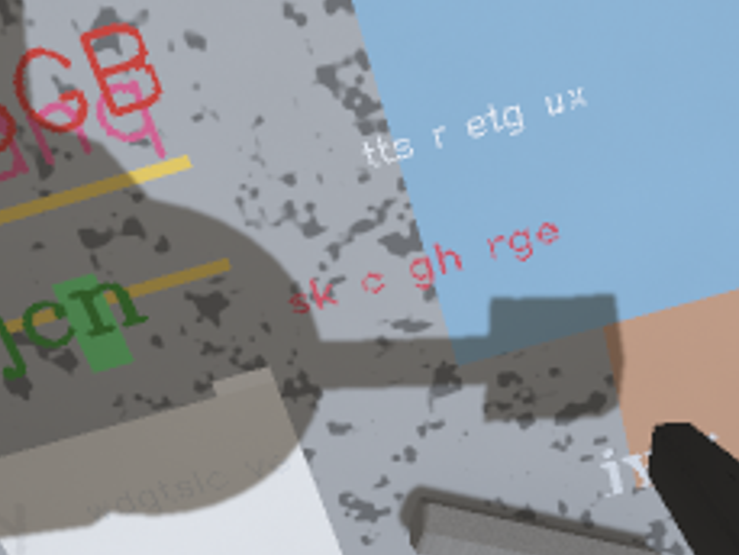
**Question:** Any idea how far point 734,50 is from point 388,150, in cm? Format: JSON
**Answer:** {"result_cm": 5.4}

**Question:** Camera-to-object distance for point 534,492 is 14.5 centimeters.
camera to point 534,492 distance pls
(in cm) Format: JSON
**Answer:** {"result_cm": 14.5}

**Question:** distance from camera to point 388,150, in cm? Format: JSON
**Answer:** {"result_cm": 11.4}

